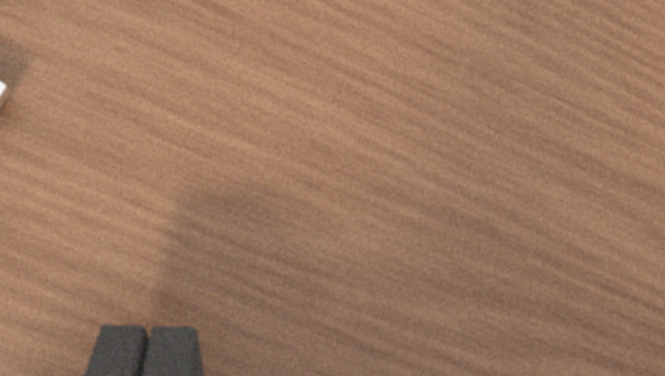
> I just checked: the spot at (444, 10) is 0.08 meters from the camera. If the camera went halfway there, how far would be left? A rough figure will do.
0.04 meters
